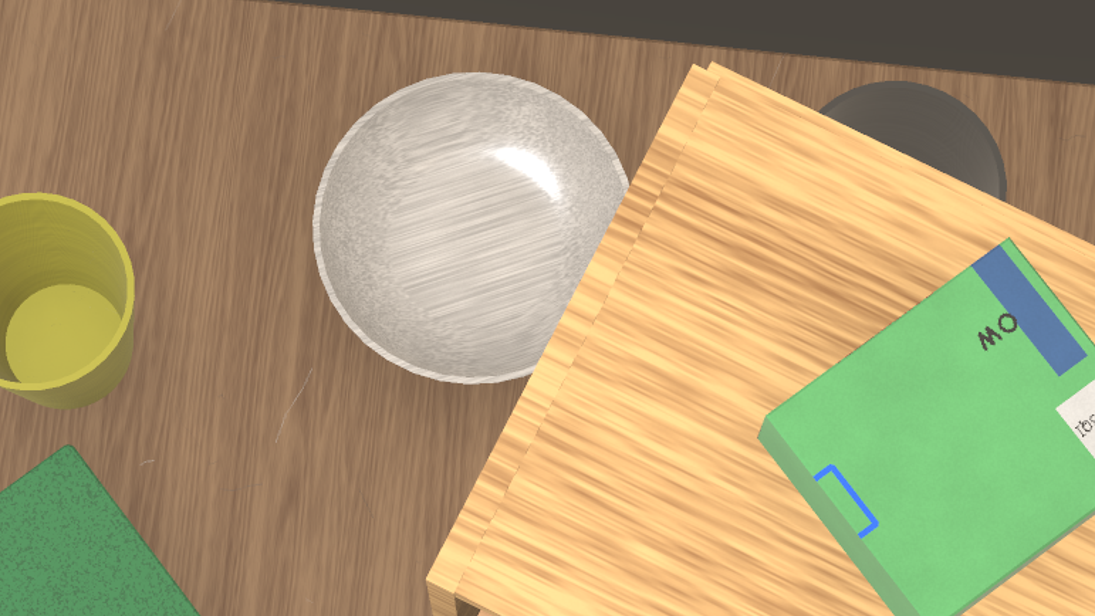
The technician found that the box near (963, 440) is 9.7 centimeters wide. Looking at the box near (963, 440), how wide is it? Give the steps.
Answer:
True size = 9.7 cm (your figure)
So the width is 9.7 cm.
